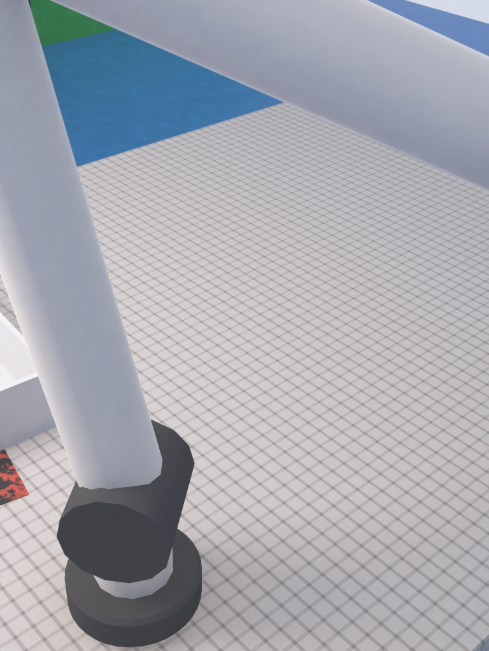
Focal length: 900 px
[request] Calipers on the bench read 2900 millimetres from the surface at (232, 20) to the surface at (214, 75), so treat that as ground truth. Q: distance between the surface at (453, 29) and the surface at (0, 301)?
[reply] 3256 millimetres
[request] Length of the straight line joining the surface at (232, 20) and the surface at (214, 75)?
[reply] 2900 millimetres
